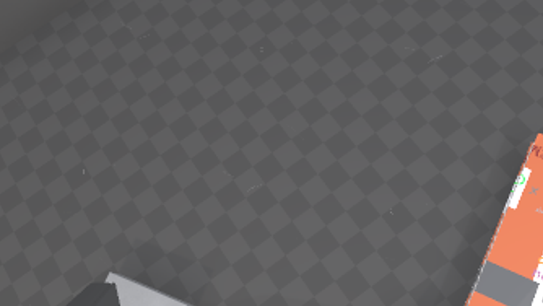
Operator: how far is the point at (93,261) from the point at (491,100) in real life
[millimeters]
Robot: 418
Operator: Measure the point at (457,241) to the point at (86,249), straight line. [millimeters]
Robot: 356
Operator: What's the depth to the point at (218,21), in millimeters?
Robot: 548
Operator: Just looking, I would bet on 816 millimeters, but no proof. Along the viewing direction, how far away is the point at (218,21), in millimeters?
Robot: 548
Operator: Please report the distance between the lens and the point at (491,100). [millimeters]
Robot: 441
